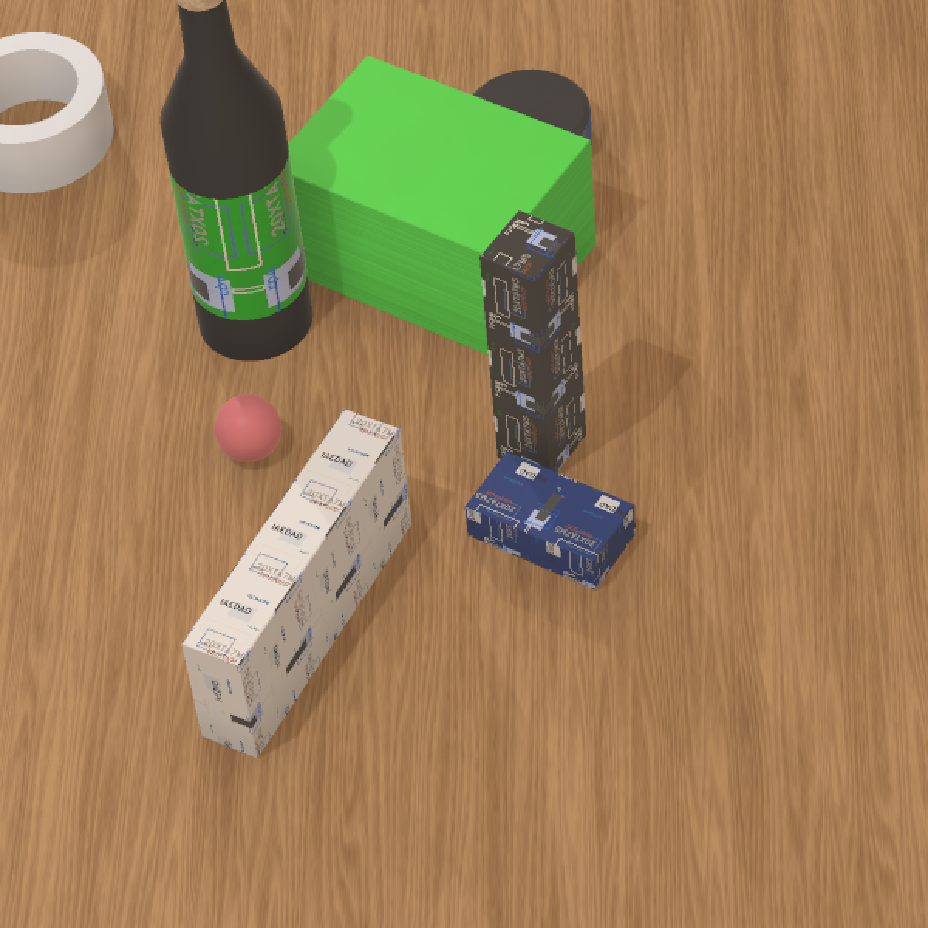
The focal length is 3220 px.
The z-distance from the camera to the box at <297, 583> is 187 cm.
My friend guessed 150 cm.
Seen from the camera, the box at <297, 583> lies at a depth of 187 cm.
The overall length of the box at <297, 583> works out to 21 cm.
